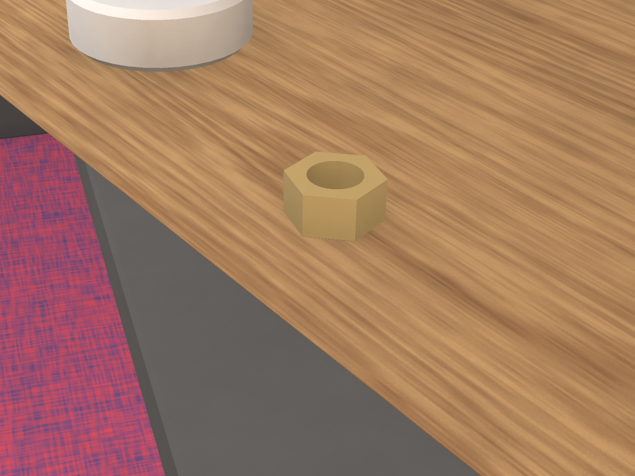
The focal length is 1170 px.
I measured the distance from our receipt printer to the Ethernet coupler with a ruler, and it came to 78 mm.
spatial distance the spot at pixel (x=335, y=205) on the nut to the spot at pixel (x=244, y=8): 200 mm
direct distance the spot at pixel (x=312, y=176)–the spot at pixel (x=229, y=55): 163 mm
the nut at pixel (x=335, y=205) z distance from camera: 478 mm
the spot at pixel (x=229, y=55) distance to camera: 640 mm
